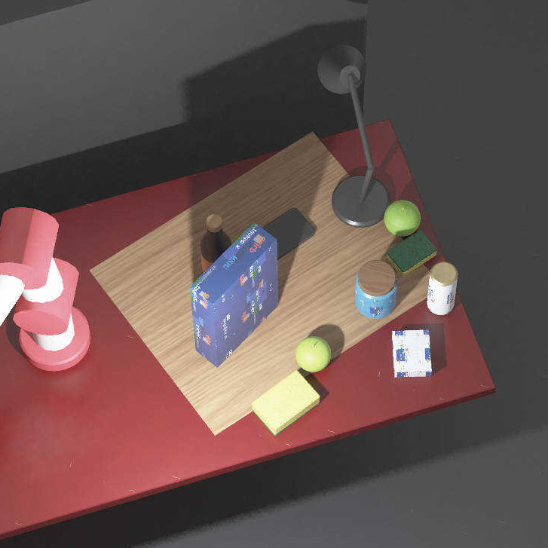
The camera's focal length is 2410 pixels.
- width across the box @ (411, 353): 0.07 metres.
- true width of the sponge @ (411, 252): 0.06 metres.
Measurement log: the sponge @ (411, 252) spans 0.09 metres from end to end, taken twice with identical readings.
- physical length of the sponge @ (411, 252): 0.09 metres.
